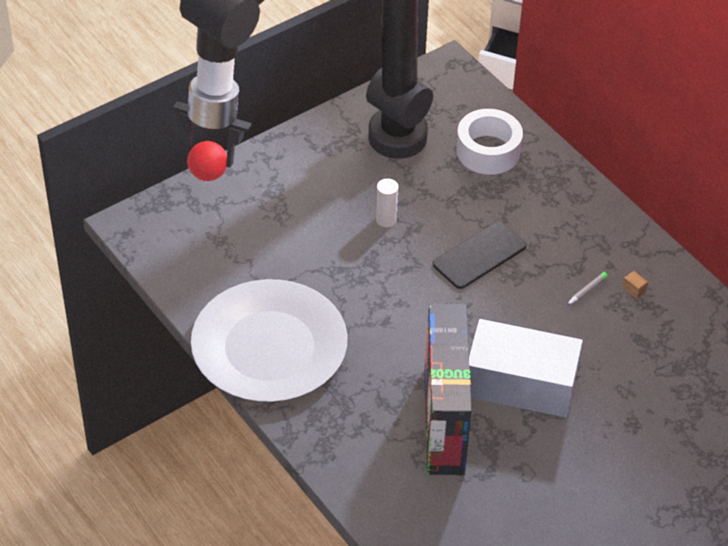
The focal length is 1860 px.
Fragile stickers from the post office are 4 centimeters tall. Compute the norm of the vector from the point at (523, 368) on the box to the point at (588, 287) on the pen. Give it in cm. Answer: Approx. 26 centimeters.
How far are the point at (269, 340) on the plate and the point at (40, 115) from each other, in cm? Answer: Approx. 161 centimeters.
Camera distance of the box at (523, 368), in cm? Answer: Approx. 279 centimeters.
